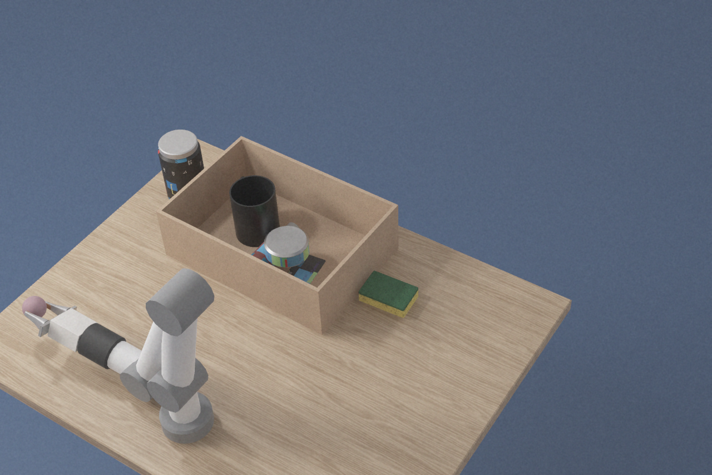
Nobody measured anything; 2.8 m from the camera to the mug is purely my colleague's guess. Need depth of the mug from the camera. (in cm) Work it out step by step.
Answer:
Physical size ≈ 14.0 cm
Opposite edges: (250, 176), (258, 246)
Size in the image = √((258 − 250)² + (246 − 176)²) = 70 px
Focal length ≈ 1080 px
Depth = focal length × physical size / size in the image = 1080 × 14.0 / 70 = 216.0 cm
